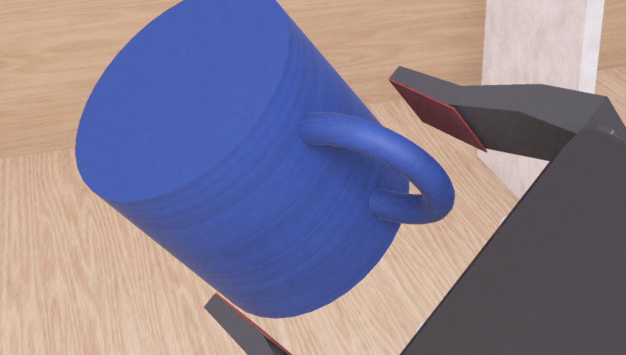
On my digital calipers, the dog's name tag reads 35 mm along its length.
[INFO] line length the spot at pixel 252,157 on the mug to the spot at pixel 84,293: 2084 mm.
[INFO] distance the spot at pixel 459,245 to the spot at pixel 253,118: 2234 mm.
